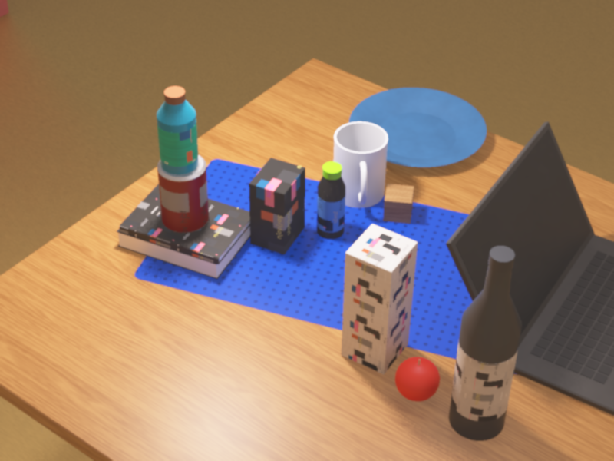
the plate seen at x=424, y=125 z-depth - 7 ft
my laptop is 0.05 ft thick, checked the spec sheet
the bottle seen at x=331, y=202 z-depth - 6 ft
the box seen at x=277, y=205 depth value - 6 ft
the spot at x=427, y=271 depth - 6 ft
